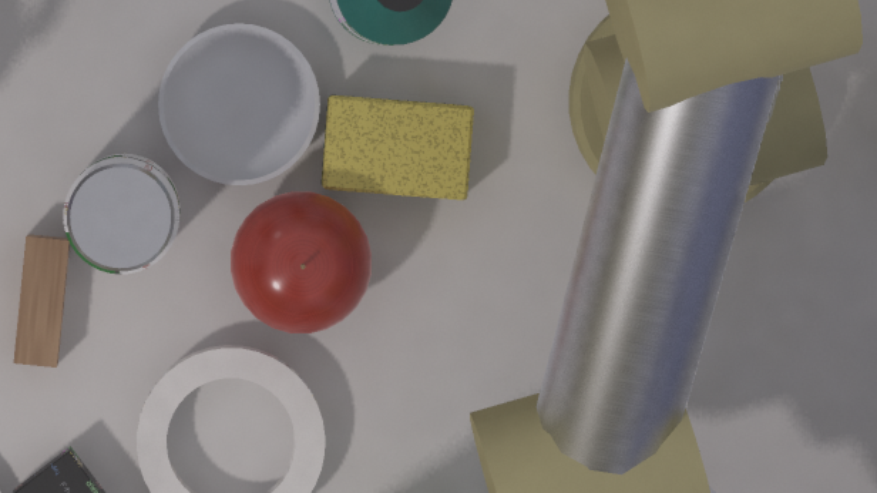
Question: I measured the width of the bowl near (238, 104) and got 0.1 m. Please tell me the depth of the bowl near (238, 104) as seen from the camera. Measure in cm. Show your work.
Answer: Physical size = 10.0 cm, as given
Edge pixels: (182, 48), (295, 160)
Size in pixels = √((295 - 182)² + (160 - 48)²) = 159 px
Focal length ≈ 3940 px
Depth = focal length · physical size / size in pixels = 3940 · 10.0 / 159 = 247.8 cm
